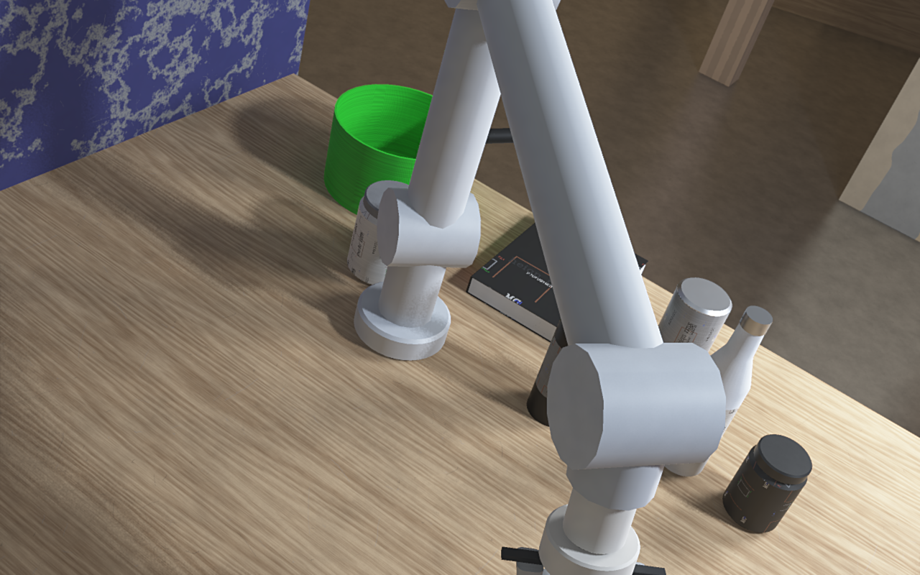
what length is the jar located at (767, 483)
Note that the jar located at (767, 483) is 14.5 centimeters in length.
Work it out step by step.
Physical span = 14.5 cm (your figure)
So the length is 14.5 cm.
